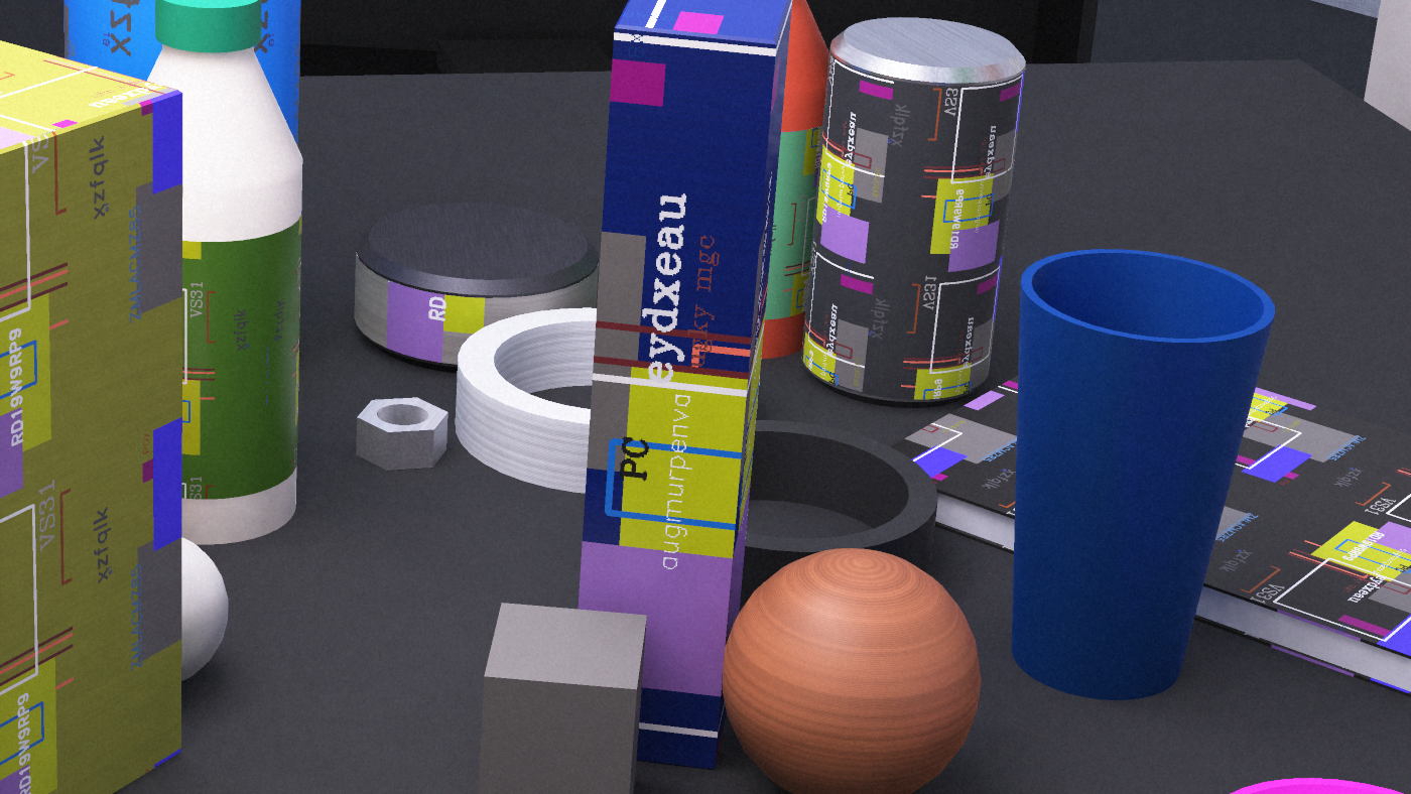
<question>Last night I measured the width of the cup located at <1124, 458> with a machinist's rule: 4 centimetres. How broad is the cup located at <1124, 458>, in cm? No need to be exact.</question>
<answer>4 centimetres</answer>
